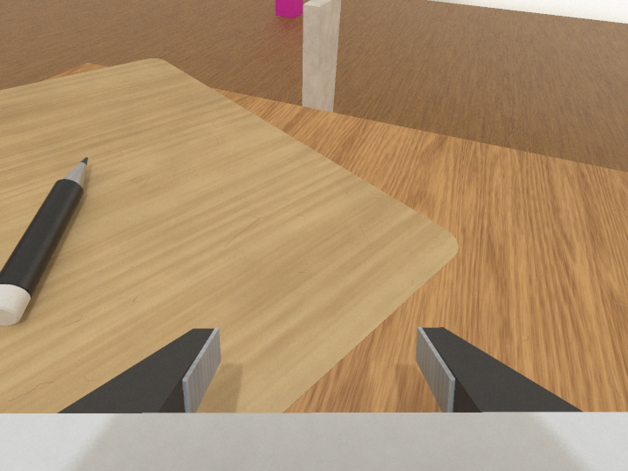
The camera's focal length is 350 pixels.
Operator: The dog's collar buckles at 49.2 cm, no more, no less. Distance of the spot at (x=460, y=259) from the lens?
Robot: About 21.9 cm.
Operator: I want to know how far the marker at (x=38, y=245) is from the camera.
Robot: About 19.5 cm.
